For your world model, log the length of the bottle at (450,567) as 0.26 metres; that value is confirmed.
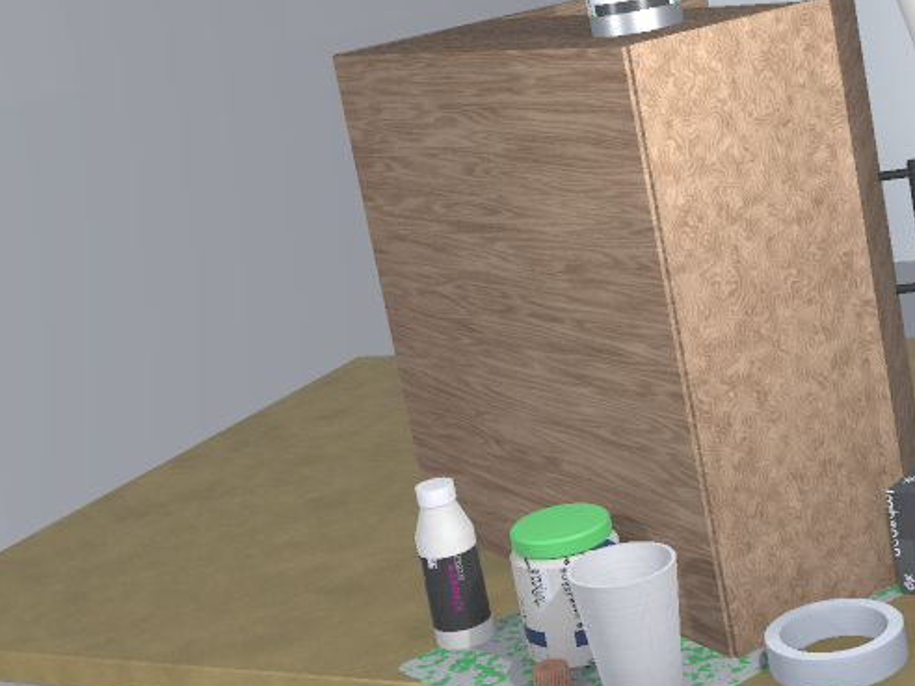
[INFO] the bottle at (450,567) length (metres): 0.26
